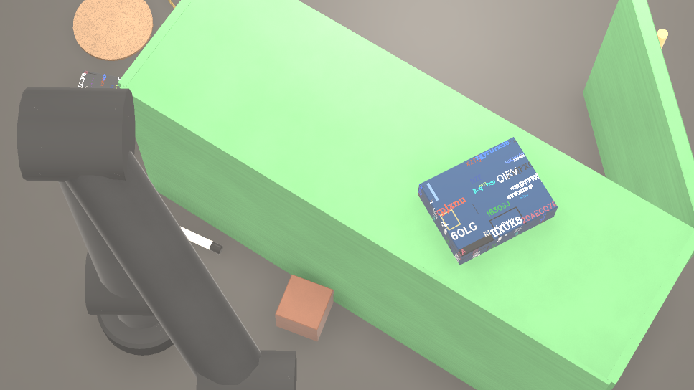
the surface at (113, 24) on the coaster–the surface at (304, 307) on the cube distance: 0.42 meters
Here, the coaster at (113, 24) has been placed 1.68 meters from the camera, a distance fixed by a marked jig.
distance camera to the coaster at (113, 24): 1.68 meters
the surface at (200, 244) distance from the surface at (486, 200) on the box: 0.4 meters
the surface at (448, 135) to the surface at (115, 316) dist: 0.42 meters
